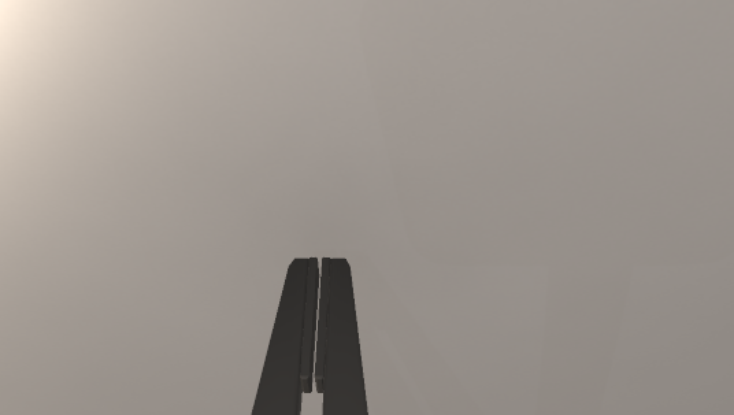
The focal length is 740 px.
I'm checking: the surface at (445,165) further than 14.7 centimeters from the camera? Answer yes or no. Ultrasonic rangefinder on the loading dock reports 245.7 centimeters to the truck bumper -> No.
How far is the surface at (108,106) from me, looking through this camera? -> Approx. 10.4 centimeters.
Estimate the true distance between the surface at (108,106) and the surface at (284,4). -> Approx. 3.2 centimeters.
